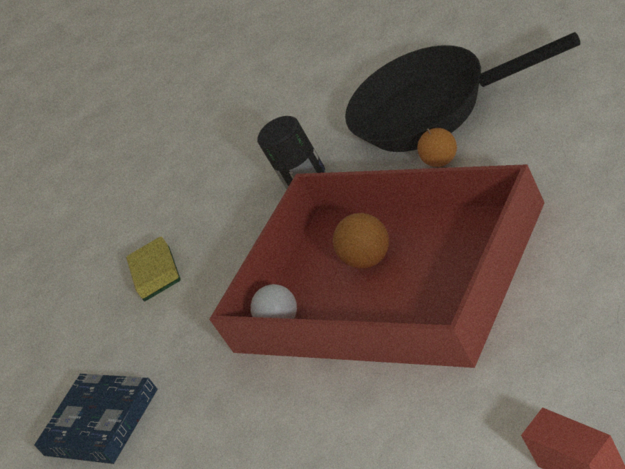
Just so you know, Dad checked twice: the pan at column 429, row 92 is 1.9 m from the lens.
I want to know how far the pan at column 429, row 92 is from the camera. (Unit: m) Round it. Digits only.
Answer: 1.9
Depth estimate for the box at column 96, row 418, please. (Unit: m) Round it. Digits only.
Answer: 1.7
